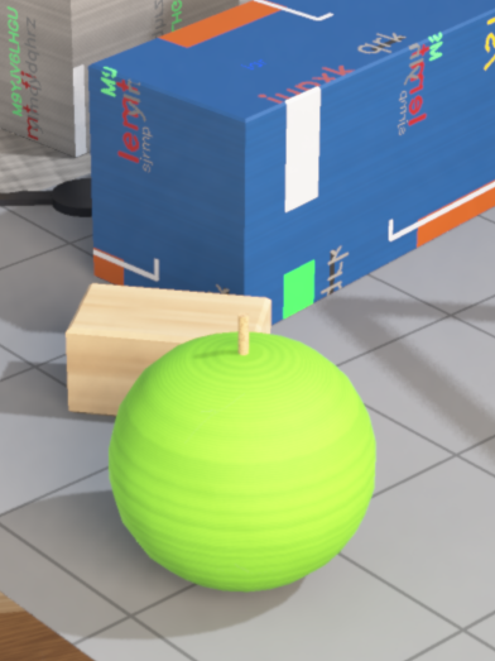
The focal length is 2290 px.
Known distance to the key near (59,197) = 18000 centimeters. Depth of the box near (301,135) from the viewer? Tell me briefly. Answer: Approximately 66.4 centimeters.
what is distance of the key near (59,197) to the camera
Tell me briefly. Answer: I think there's been a mix-up: it looks like 75.5 centimeters, not 18000 centimeters.
